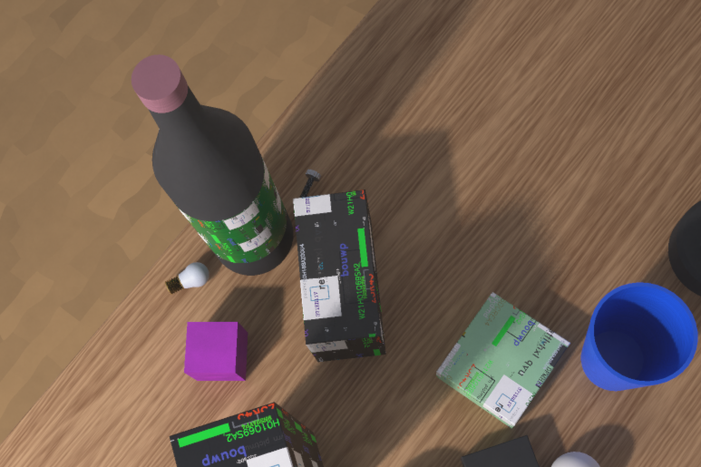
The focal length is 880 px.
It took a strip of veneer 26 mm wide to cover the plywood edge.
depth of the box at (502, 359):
732 mm.
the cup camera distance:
741 mm.
